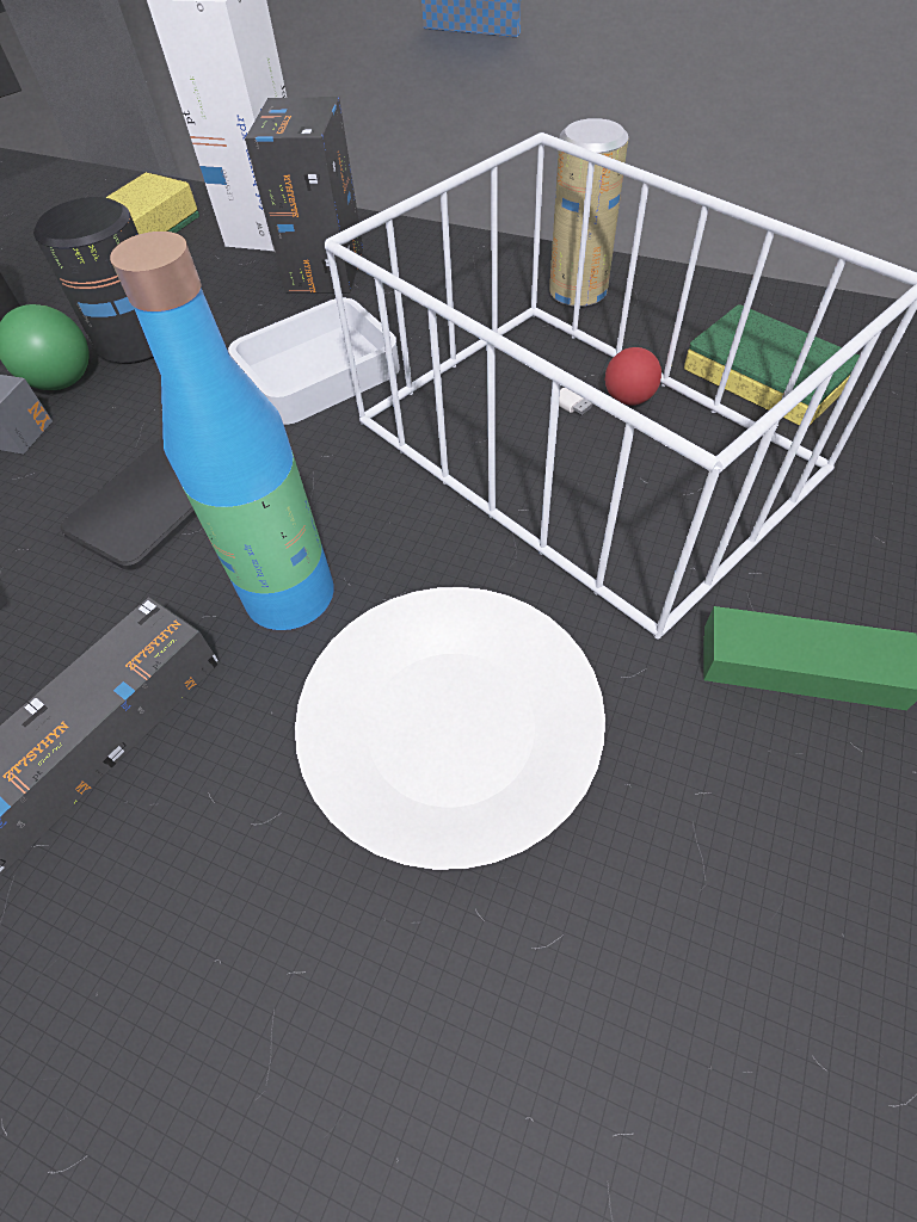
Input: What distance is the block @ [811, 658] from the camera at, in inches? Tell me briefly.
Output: I'd estimate 15.7 inches.
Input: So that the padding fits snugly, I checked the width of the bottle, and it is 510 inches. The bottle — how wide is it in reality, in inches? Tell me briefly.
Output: That 510 inches doesn't fit this picture. I'd estimate 2.2 inches.
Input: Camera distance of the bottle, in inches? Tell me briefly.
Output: The depth is 13.1 inches.
